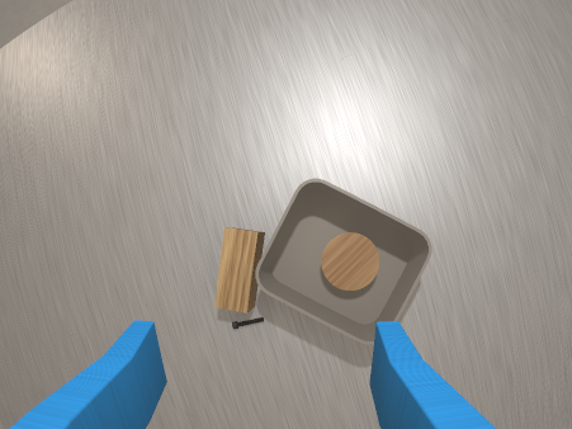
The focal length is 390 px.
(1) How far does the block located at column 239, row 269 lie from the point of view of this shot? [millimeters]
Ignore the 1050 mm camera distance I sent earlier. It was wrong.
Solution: About 354 mm.
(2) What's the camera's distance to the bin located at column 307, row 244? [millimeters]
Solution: 380 mm from the camera.
